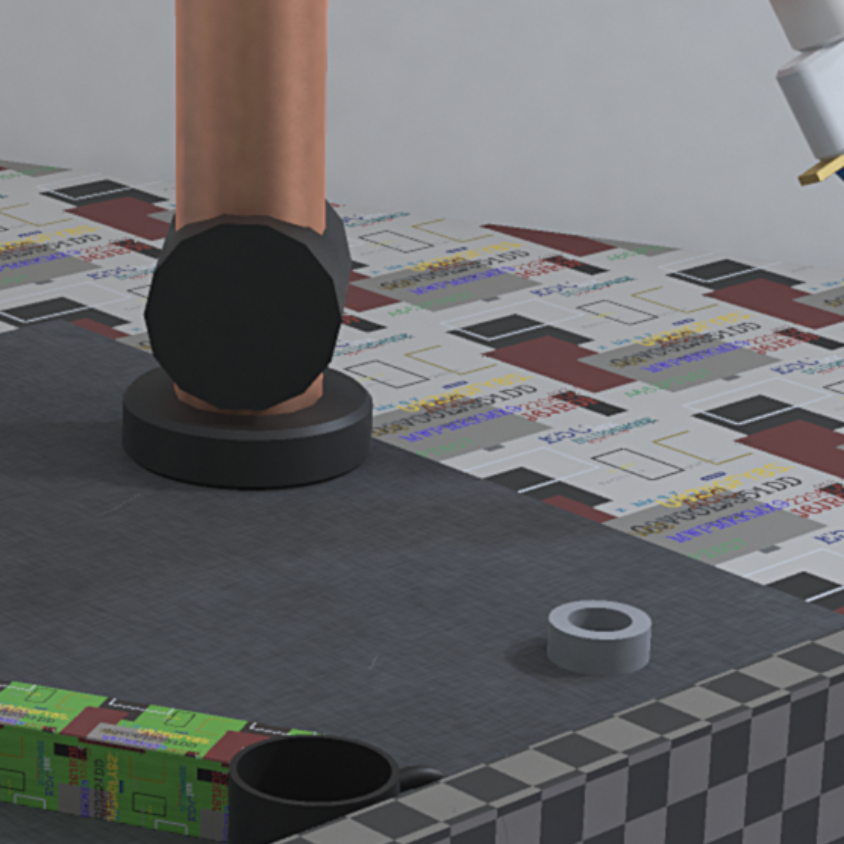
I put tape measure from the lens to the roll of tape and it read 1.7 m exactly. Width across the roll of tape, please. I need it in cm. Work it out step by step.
Depth ~ 170.0 cm (from the question)
Edges: (549, 634), (649, 641)
Span in pixels = sqrt((649 - 549)**2 + (641 - 634)**2) = 100 px
Focal length ~ 3500 px
Actual span = depth * span in pixels / focal length = 170.0 * 100 / 3500 = 4.9 cm
